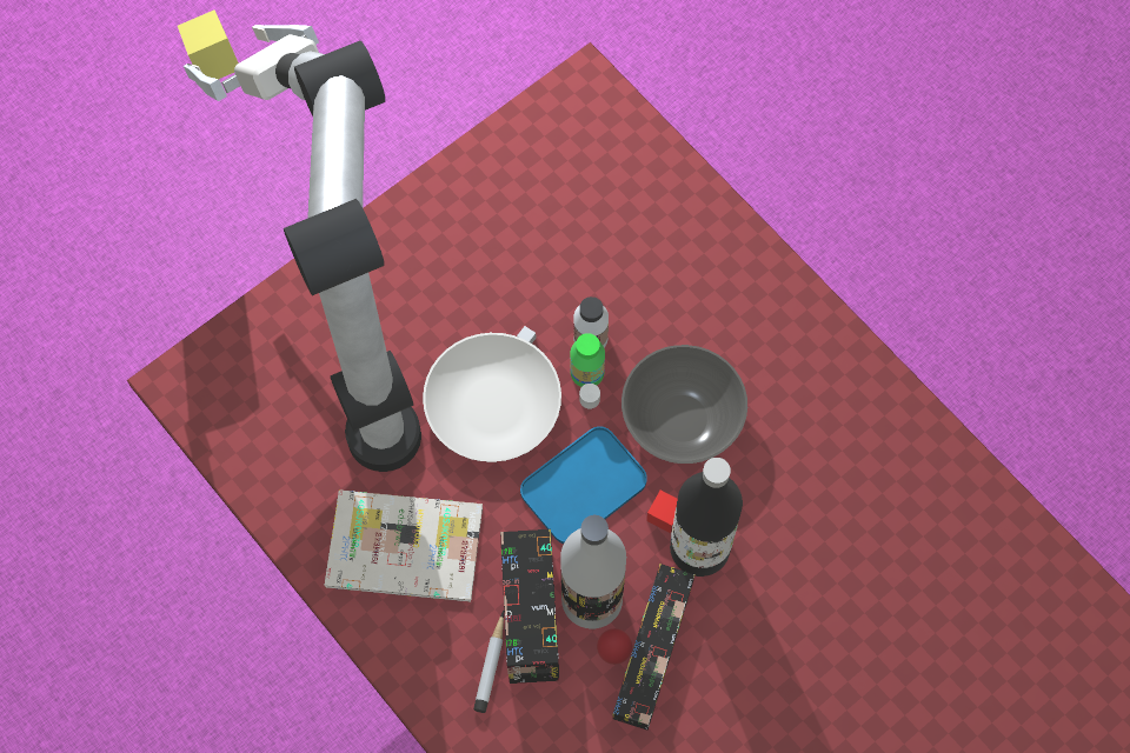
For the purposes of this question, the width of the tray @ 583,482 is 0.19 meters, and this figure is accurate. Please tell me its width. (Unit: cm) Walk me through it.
Physical span ≈ 19.0 cm (given)
There's nothing to calculate: the width is 19.0 cm.
